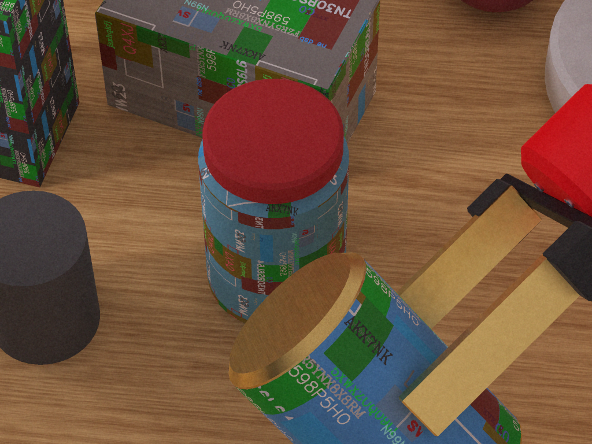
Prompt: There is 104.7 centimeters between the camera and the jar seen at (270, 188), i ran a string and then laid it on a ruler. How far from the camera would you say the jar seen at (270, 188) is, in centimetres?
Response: 104.7 cm

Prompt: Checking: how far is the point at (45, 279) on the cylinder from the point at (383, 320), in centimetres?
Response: 25.4 cm

